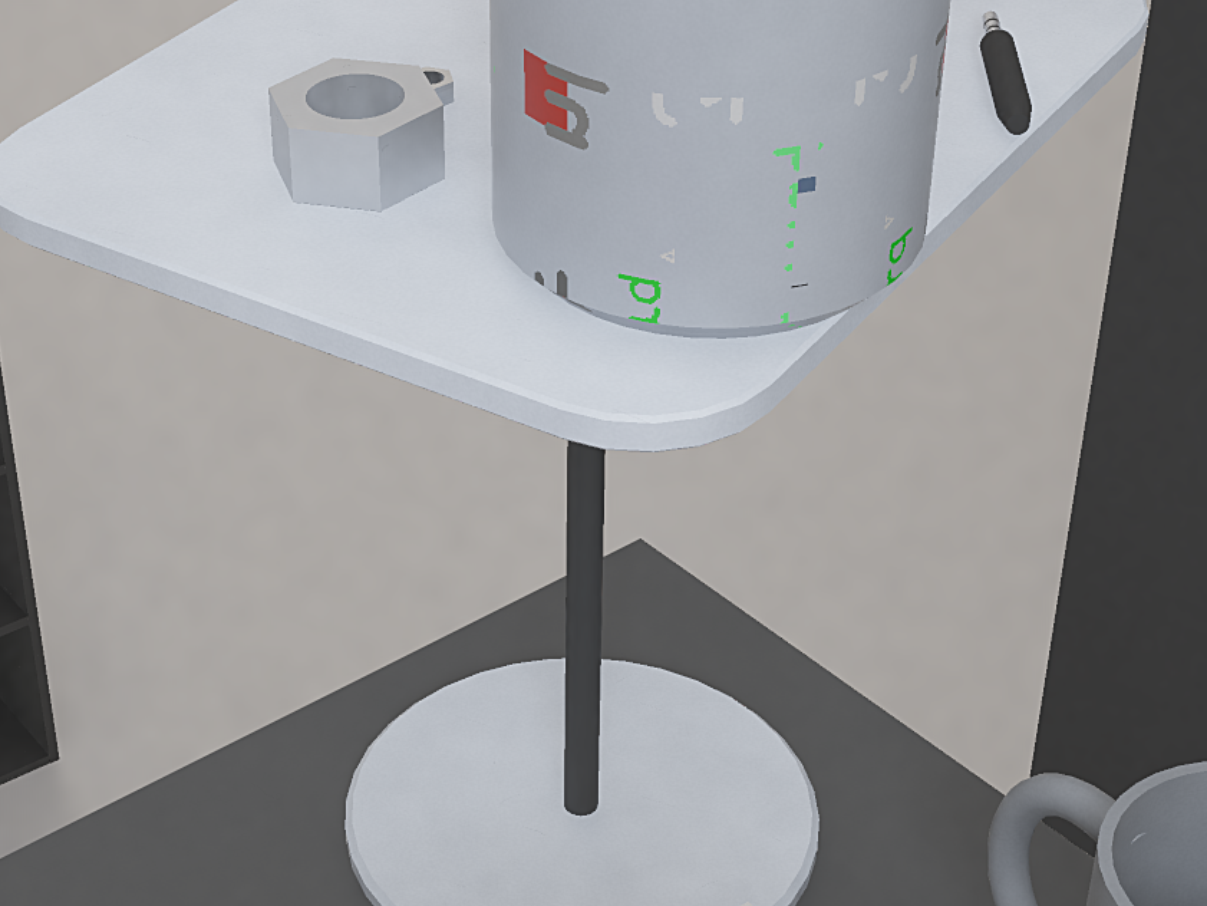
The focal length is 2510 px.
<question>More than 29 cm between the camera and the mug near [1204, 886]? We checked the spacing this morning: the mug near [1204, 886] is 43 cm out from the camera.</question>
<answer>Yes.</answer>
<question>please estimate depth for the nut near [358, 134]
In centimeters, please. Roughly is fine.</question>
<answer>37 cm.</answer>
